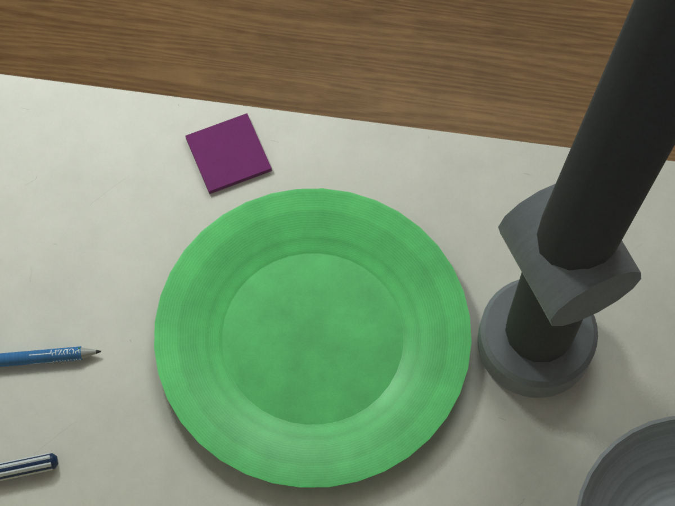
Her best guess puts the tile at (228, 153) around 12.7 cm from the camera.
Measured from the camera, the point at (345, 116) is 211.4 cm away.
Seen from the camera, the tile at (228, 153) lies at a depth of 135.1 cm.
